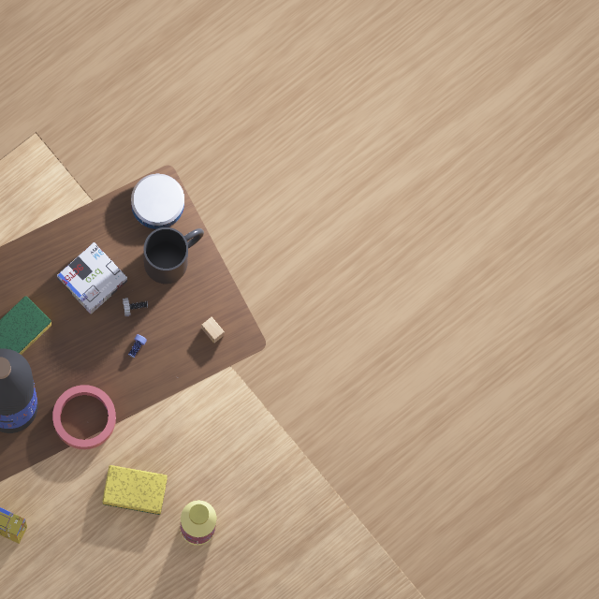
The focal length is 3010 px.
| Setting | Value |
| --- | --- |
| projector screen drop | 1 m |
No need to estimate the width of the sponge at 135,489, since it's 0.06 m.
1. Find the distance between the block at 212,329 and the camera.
It's 4.54 m away.
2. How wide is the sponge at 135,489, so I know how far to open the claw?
You said it's 0.06 m.
